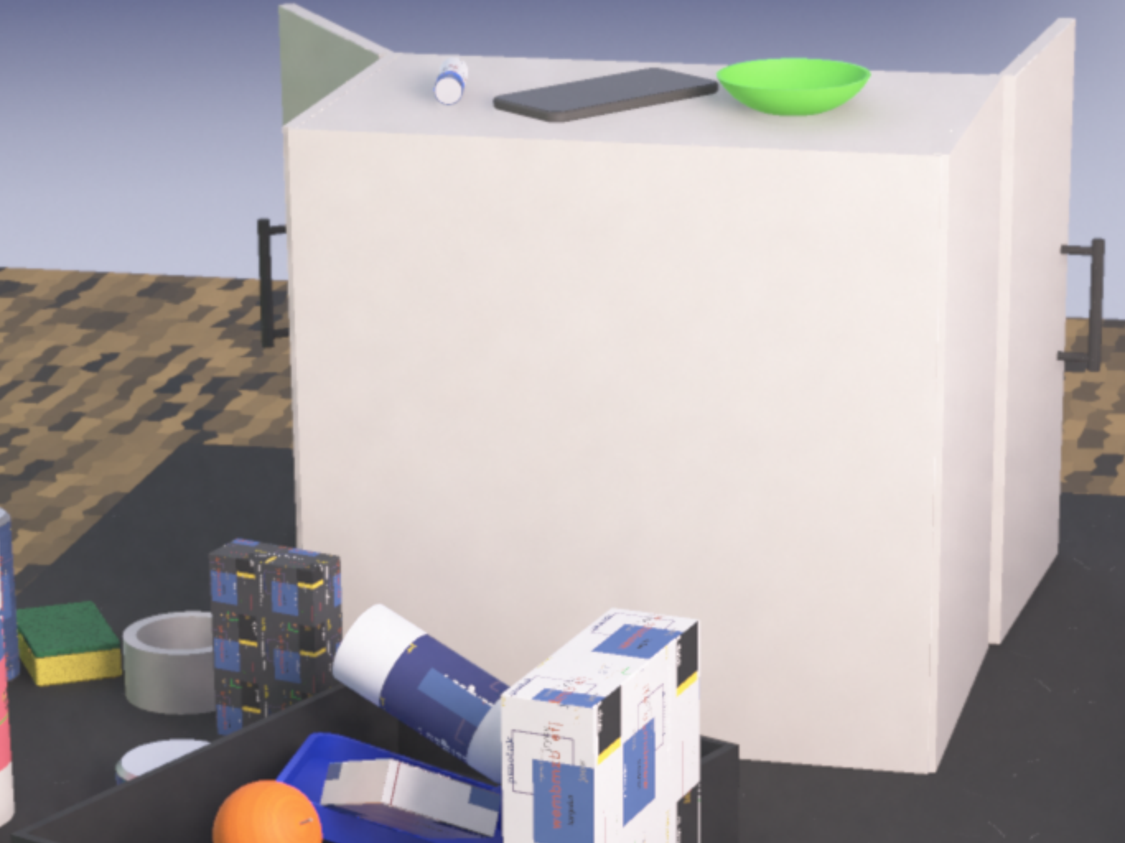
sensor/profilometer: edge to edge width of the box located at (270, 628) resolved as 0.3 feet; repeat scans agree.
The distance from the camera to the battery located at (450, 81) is 8.8 feet.
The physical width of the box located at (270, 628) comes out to 0.3 feet.
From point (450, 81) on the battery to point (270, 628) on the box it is 1.3 feet.
